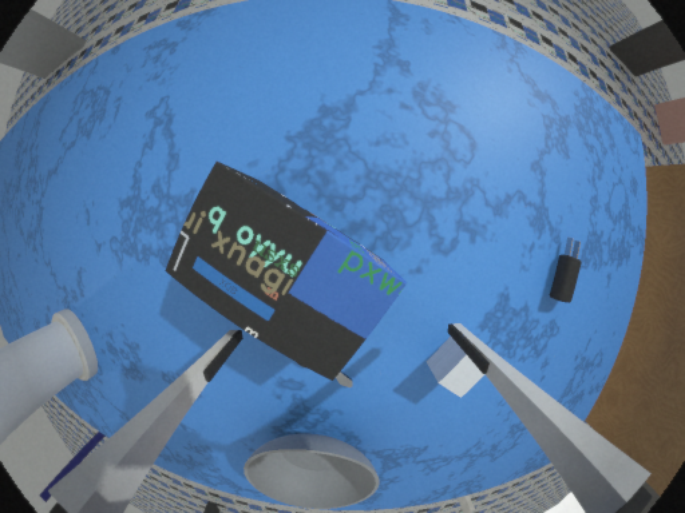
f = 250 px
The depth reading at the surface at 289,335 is 9.8 cm.
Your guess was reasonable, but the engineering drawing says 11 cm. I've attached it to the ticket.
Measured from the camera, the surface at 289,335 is 11 cm away.
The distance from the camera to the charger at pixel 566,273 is 15.9 cm.
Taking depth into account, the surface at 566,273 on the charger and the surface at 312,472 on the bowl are 32.9 cm apart.
